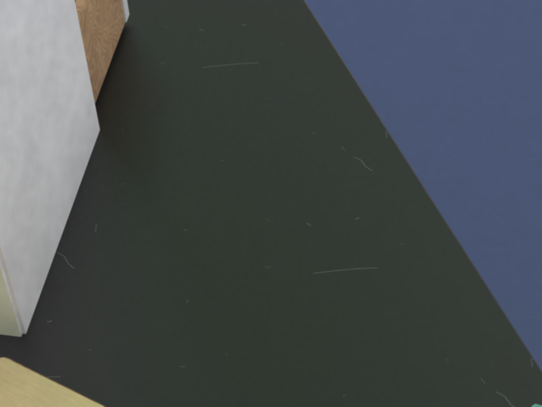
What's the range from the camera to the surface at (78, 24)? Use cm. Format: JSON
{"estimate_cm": 127.7}

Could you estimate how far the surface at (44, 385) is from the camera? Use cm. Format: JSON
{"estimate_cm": 116.9}

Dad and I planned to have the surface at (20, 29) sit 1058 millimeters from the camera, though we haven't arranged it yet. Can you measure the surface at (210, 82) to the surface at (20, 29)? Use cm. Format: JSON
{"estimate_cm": 31.3}

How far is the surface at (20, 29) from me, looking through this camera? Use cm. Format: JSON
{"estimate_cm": 113}

